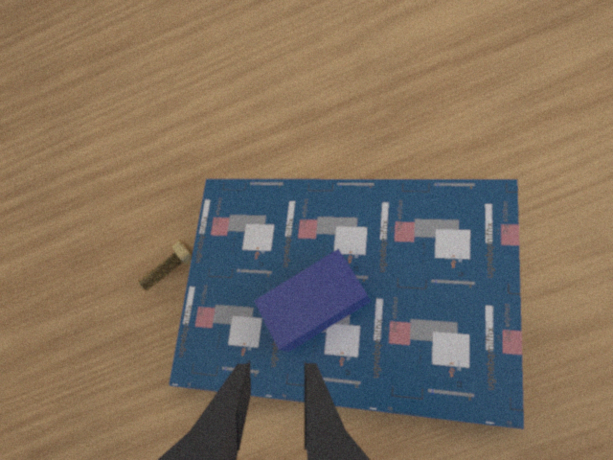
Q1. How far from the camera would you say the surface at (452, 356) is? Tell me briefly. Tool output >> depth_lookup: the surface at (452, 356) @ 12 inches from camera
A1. The camera is 12 inches from the surface at (452, 356).

